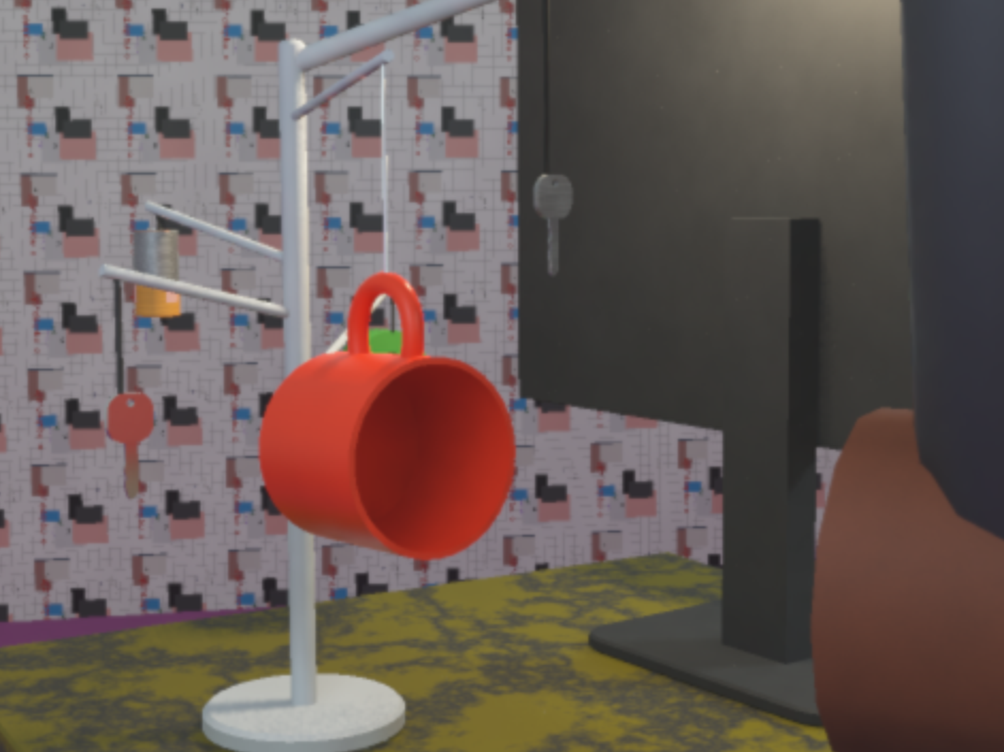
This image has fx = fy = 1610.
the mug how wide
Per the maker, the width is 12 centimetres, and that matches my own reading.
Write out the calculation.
Physical span = 12.0 cm (your figure)
Answer: 12.0 cm
